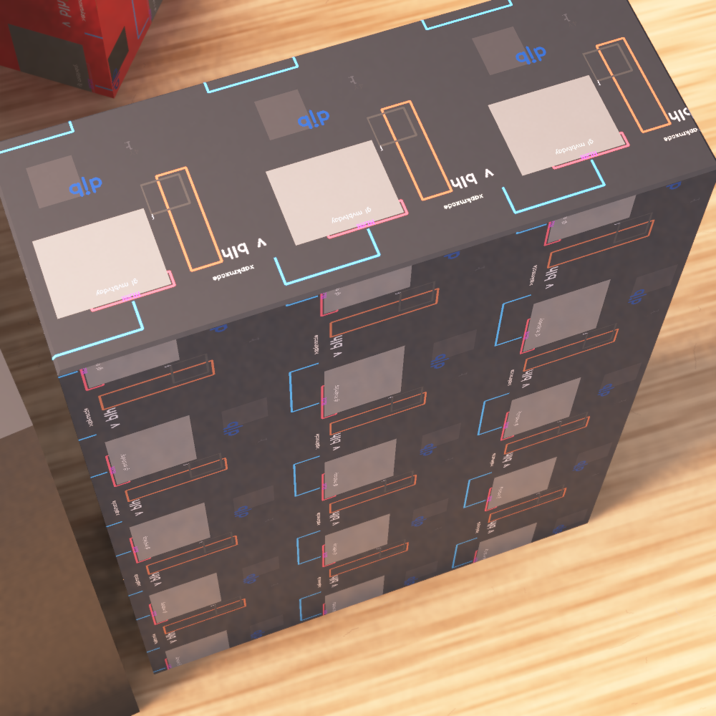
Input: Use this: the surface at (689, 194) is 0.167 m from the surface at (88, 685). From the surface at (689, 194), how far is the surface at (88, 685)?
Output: 0.167 m.
